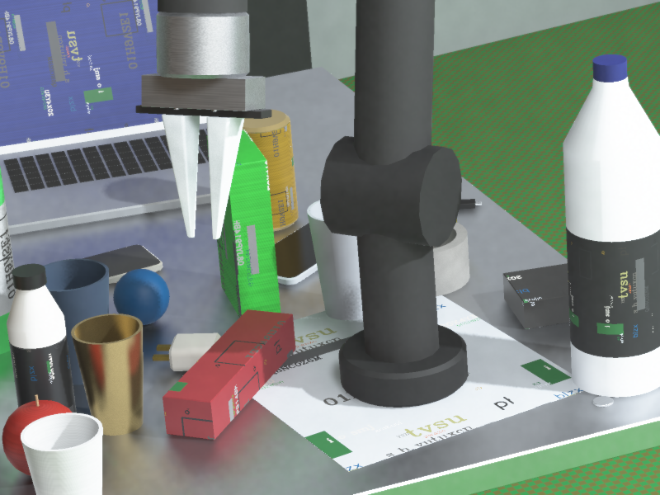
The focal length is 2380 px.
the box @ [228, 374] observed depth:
2.19 m.
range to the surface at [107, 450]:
2.16 m.
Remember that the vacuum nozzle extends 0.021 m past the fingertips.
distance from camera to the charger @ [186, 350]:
2.28 m.
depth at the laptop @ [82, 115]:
2.88 m.
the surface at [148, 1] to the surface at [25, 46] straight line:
0.16 m.
